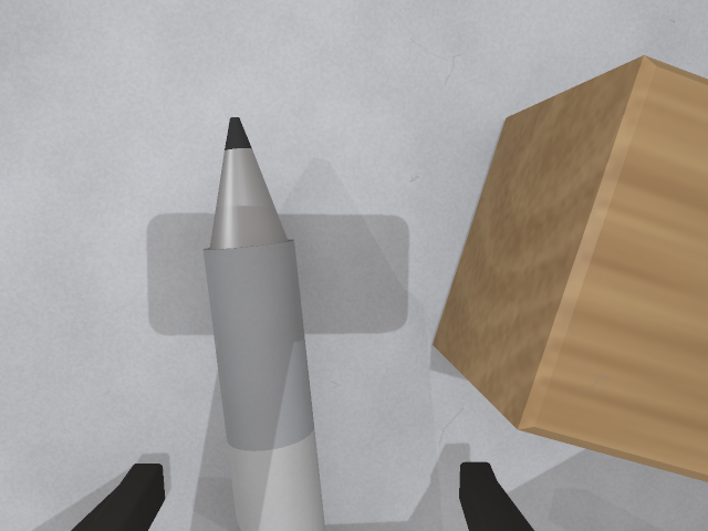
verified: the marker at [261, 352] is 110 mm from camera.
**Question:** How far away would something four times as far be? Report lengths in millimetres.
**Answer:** That would be 440 mm.

